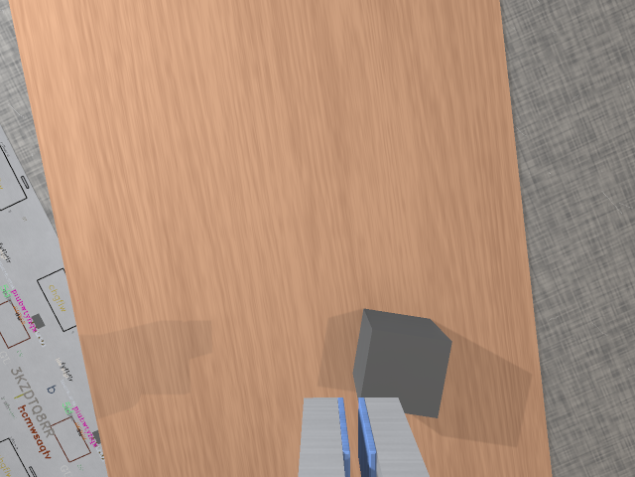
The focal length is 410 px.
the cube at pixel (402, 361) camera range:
24.7 cm
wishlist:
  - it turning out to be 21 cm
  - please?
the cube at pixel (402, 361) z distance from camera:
24.7 cm
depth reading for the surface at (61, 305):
105.1 cm
